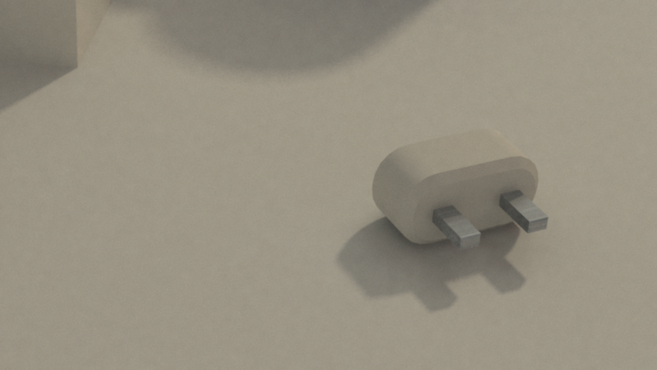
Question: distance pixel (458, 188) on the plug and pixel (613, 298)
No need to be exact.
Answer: about 5 cm

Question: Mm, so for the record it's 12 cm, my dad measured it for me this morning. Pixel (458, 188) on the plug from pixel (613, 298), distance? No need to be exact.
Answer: 12 cm

